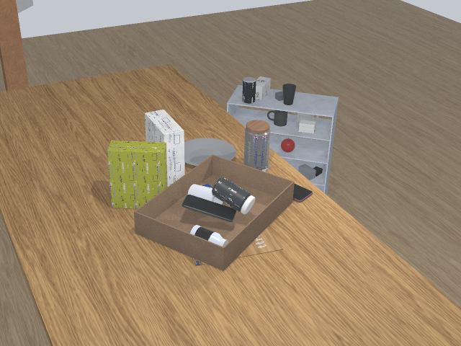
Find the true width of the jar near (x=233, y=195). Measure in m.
Approx. 0.06 metres.
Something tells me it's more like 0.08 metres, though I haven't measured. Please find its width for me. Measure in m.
Approx. 0.06 metres.
